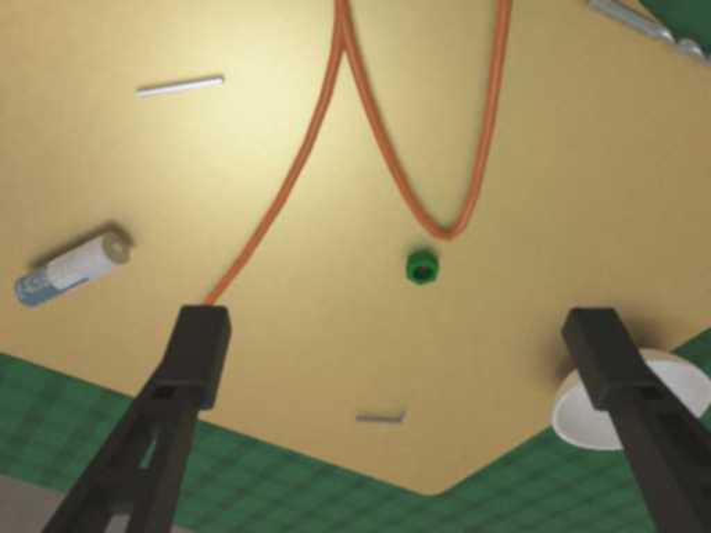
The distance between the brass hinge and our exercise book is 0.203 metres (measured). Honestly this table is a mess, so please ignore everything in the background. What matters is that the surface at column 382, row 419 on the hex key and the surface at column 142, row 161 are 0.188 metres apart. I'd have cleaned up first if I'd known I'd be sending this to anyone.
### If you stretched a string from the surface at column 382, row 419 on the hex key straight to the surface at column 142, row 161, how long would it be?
0.188 metres

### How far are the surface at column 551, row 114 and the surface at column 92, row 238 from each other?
0.183 metres

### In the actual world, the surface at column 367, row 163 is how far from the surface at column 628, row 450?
0.143 metres

